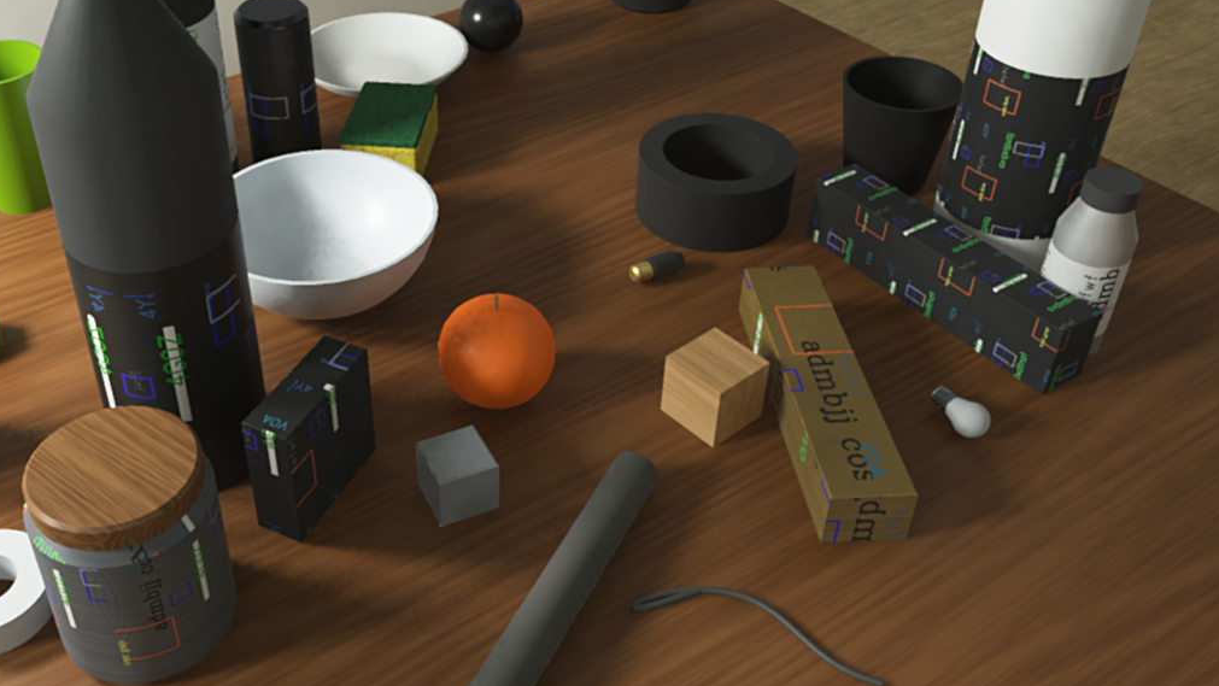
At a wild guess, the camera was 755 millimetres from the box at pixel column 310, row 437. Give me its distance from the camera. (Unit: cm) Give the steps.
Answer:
True size ≈ 9.4 cm
Edge pixels: (255, 503), (368, 362)
Size in pixels = √((368 − 255)² + (503 − 362)²) = 181 px
Focal length ≈ 1250 px
Distance = focal length × true size ÷ size in pixels = 1250 × 9.4 ÷ 181 = 64.9 cm
